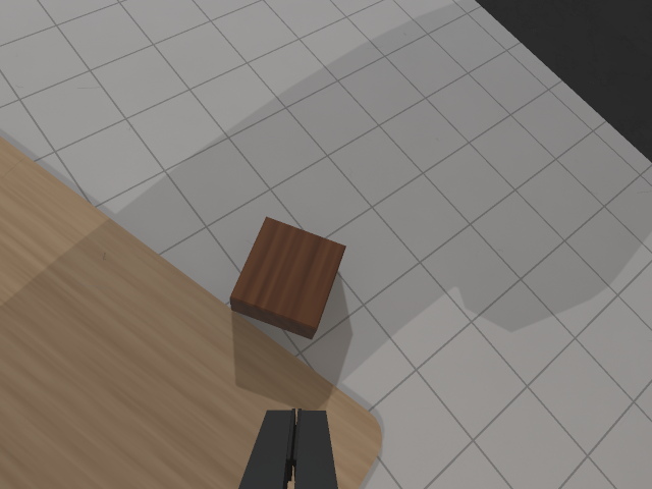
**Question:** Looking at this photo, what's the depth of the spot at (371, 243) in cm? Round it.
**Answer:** About 22 cm.

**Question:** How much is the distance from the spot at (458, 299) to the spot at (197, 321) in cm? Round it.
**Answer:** About 11 cm.

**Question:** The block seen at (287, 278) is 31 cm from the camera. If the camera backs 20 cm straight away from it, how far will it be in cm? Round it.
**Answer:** 51 cm.

